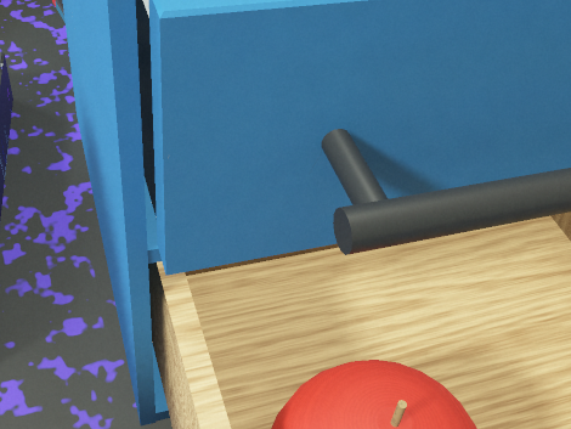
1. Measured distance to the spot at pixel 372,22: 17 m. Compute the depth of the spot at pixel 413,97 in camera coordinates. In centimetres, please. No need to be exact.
19 centimeters.
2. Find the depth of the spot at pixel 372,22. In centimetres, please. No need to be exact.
I think there's been a mix-up: it looks like 17 centimeters, not 17 m.
